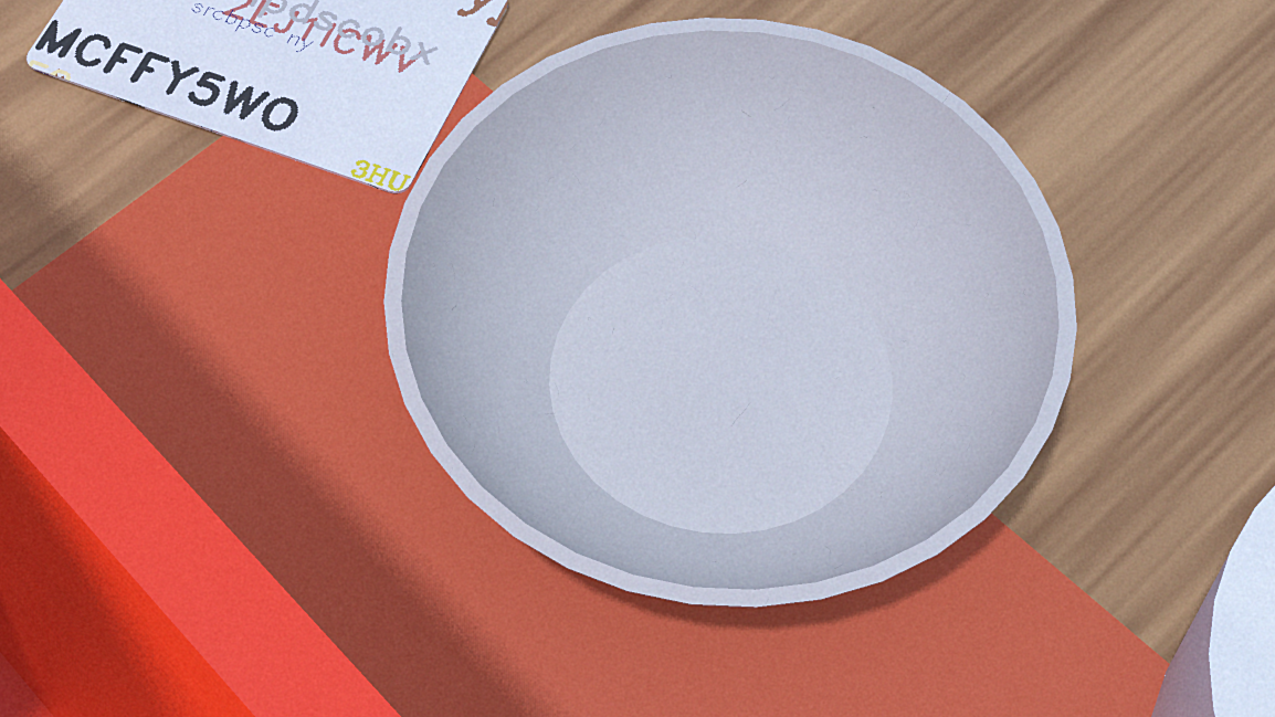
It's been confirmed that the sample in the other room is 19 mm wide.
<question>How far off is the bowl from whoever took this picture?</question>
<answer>440 mm.</answer>
